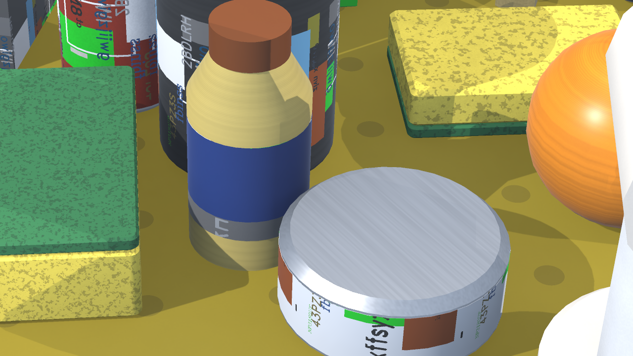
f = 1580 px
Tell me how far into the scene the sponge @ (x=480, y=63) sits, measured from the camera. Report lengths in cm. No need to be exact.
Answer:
69
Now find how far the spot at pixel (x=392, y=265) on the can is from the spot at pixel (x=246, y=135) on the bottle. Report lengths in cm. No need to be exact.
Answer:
7
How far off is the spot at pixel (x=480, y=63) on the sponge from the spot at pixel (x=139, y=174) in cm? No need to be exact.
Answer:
16
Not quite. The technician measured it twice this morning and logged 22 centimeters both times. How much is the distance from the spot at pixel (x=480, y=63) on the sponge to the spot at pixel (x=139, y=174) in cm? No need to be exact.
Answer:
22
